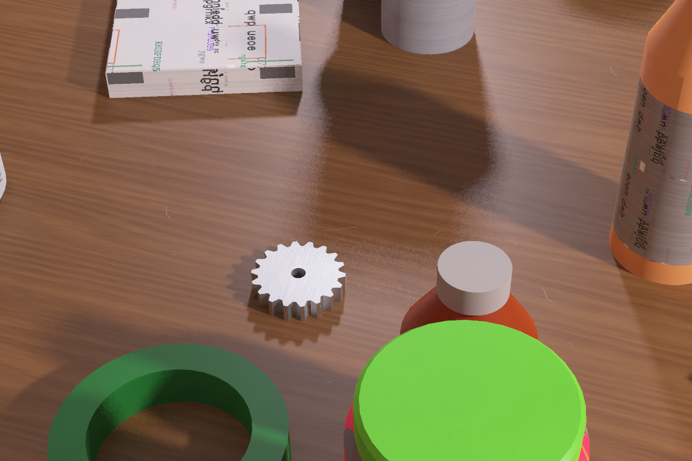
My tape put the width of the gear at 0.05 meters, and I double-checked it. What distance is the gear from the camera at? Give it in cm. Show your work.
Physical size ≈ 5.0 cm (as stated)
Edge pixels: (252, 284), (345, 277)
Size in the image = sqrt((345 - 252)^2 + (284 - 277)^2) = 93 px
Focal length ≈ 1200 px
Distance from the camera = focal length * physical size / size in the image = 1200 * 5.0 / 93 = 64.5 cm
